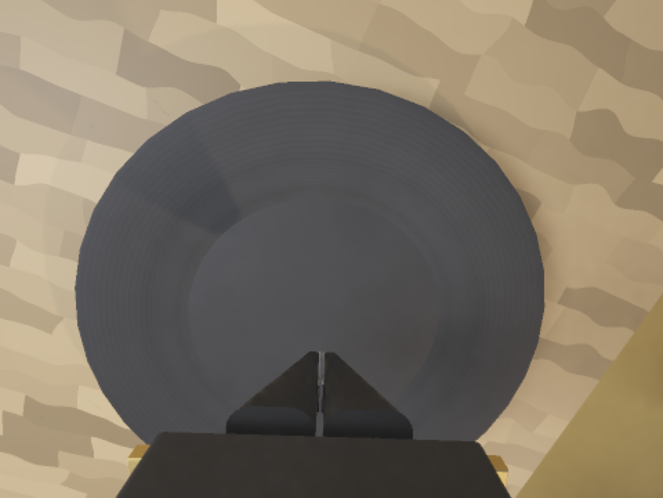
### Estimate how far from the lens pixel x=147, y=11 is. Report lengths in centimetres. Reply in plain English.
Pixel x=147, y=11 is at a depth of 15 cm.

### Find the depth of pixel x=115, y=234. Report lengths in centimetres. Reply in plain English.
The distance from the camera to pixel x=115, y=234 is 17 cm.

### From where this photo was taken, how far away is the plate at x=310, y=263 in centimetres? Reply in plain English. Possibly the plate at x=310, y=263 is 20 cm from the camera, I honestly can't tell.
The distance between the lens and the plate at x=310, y=263 is 19 cm.

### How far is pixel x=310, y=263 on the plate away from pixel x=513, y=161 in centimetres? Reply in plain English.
A straight line from pixel x=310, y=263 on the plate to pixel x=513, y=161 would be 12 cm long.

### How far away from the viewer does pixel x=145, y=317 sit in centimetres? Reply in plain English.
Pixel x=145, y=317 is at a depth of 19 cm.

